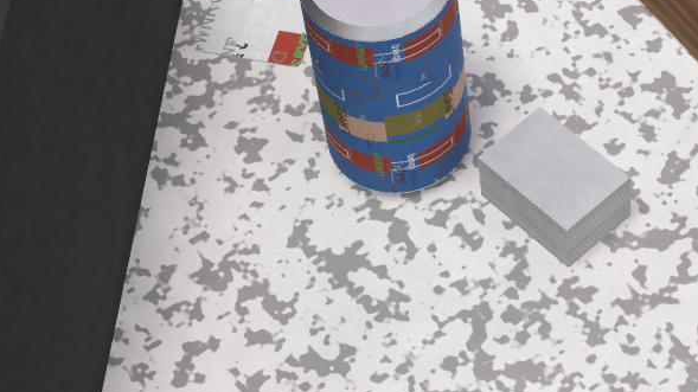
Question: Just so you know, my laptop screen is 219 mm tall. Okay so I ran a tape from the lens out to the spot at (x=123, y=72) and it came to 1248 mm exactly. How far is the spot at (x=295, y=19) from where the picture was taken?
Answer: 1361 mm

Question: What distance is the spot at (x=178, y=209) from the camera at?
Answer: 1295 mm

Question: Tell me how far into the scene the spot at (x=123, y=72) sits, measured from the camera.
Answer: 1248 mm

